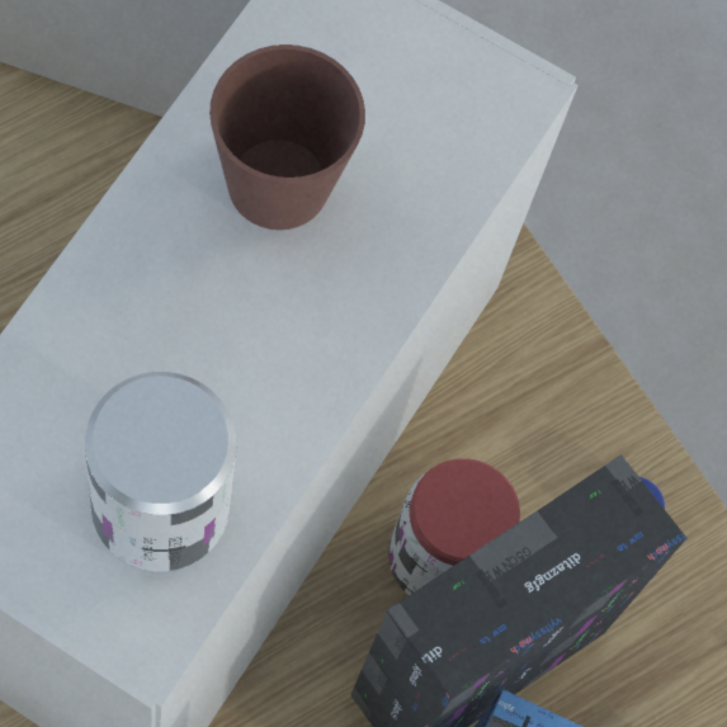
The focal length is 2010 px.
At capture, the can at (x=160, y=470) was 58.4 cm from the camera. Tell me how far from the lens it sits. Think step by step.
Depth ≈ 58.4 cm (from the question)
There's nothing to calculate: the depth is 58.4 cm.
